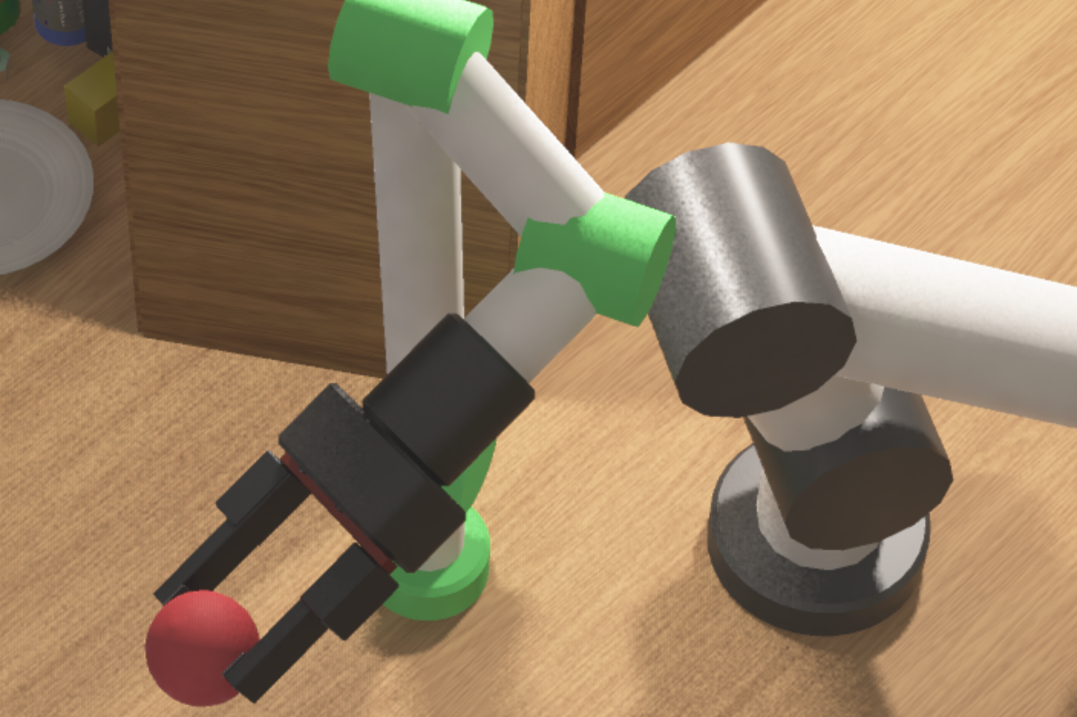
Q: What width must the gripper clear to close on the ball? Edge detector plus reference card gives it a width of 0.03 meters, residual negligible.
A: 0.03 meters.
